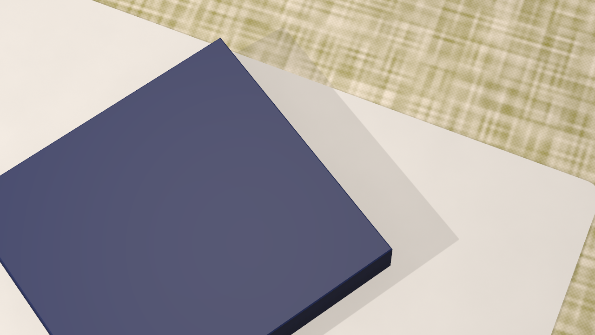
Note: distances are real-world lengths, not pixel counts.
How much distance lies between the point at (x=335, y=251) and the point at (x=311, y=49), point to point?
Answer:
Estimated: 17.8 centimetres.
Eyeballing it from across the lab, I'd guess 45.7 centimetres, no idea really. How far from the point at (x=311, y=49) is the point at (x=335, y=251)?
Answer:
About 17.8 centimetres, straight-line.
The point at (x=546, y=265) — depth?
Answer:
Its depth is about 96.4 centimetres.
